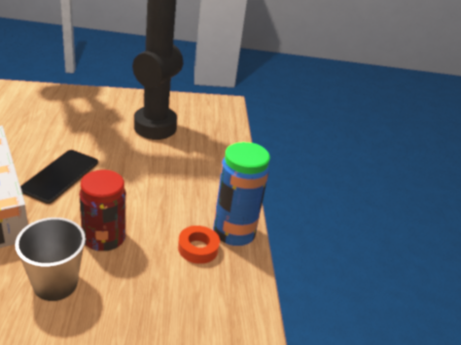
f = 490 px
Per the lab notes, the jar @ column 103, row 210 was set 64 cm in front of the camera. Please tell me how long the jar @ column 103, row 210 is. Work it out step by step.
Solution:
Depth = 64.0 cm (from the question)
Edges: (102, 170), (102, 251)
Apparent span = 251 - 170 = 81 px
Physical span = depth × apparent span / focal length = 64.0 × 81 / 490 = 10.6 cm
